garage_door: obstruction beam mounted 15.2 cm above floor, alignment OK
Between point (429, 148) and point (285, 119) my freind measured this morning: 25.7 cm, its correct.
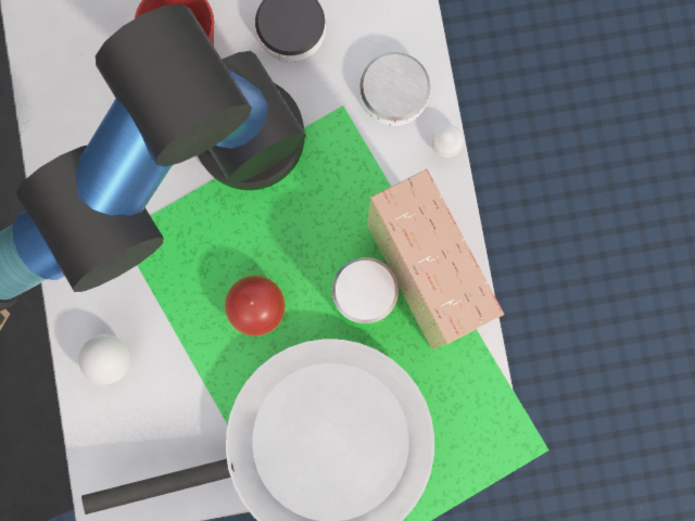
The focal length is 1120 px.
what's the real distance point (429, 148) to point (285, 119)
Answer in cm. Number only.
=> 25.7
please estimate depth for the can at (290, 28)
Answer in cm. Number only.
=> 160
